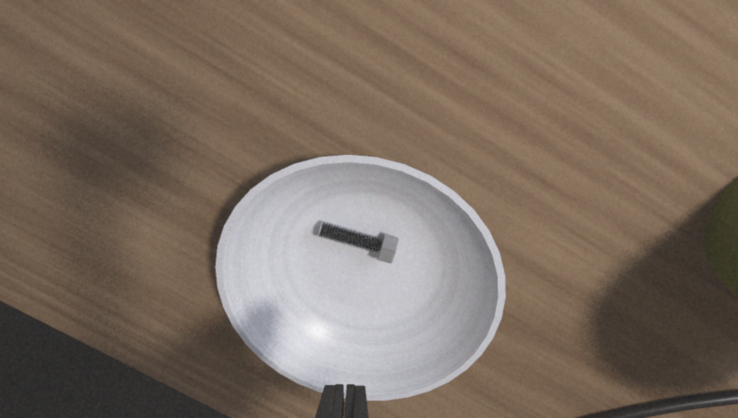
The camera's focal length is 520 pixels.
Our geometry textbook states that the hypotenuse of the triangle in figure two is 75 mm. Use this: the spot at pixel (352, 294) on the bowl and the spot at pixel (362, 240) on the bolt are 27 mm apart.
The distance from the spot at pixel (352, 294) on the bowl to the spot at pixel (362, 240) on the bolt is 27 mm.
